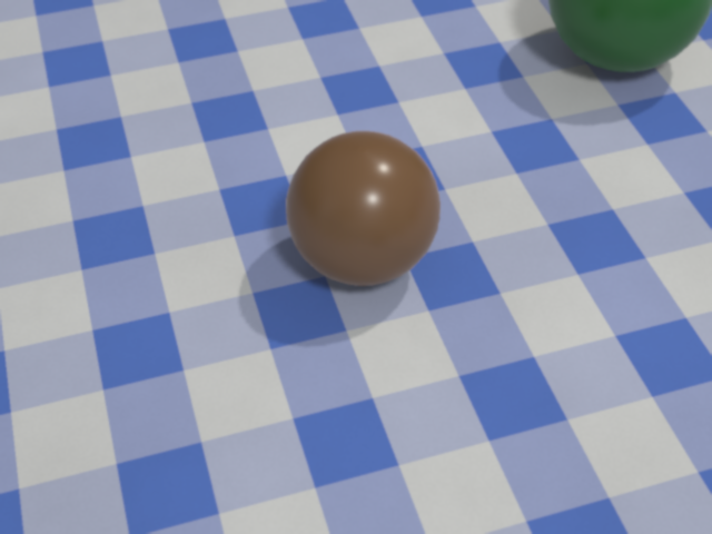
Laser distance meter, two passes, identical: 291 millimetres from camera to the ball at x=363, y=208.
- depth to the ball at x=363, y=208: 291 millimetres.
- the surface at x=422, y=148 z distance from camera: 365 millimetres.
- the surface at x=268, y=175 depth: 357 millimetres.
